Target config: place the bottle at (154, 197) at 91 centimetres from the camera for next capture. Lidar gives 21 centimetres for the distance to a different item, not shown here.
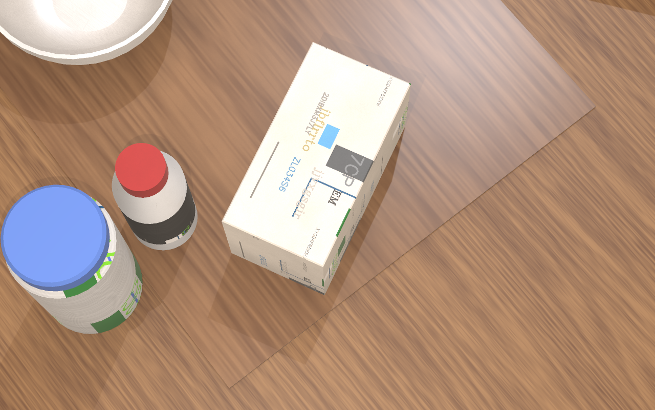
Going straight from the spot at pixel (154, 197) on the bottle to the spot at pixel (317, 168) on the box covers 10 centimetres.
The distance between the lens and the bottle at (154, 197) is 78 centimetres.
